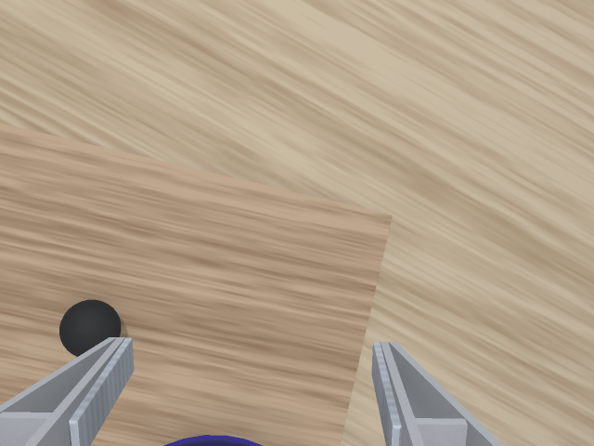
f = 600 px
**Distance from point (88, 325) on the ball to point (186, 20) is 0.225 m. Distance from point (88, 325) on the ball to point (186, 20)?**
0.225 m.

